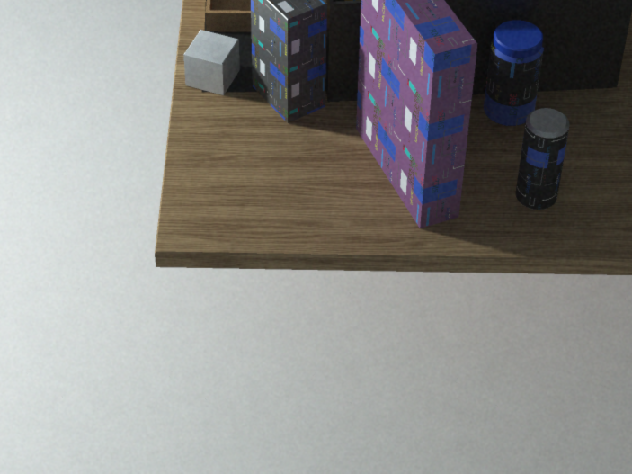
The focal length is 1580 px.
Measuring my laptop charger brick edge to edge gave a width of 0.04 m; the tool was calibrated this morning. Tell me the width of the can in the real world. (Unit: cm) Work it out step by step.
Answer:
Depth ≈ 195.5 cm
Edges: (520, 155), (563, 162)
Apparent size = √((563 - 520)² + (162 - 155)²) = 44 px
True size = depth · apparent size / focal length = 195.5 · 44 / 1580 = 5.4 cm
